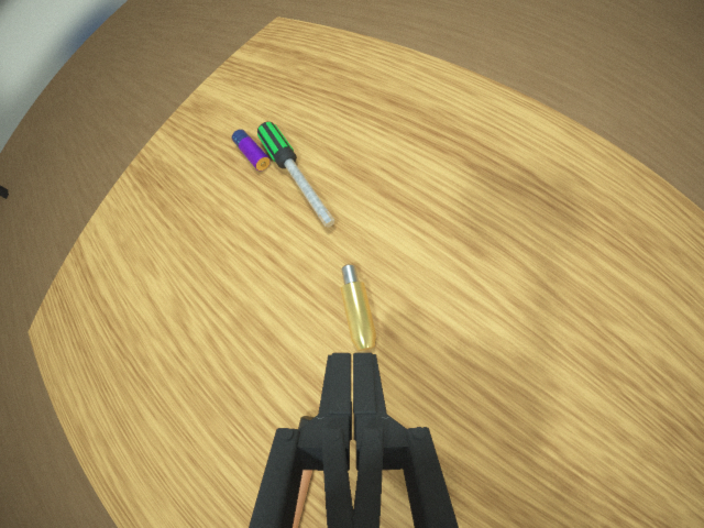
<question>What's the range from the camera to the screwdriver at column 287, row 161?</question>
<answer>25.9 cm.</answer>
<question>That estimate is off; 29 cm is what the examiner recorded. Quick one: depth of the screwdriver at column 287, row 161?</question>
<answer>29 cm.</answer>
